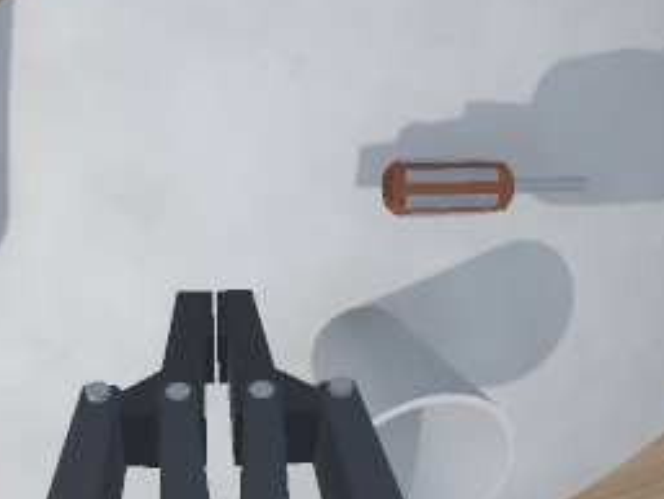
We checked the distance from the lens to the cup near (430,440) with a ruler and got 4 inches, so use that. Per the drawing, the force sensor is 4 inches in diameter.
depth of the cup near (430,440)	4 inches
